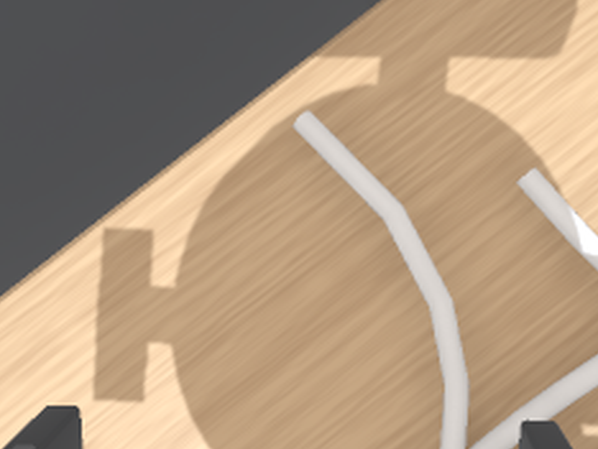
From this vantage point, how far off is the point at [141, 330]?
about 17.1 cm
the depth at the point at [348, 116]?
about 17.2 cm
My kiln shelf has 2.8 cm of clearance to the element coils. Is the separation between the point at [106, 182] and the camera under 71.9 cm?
no
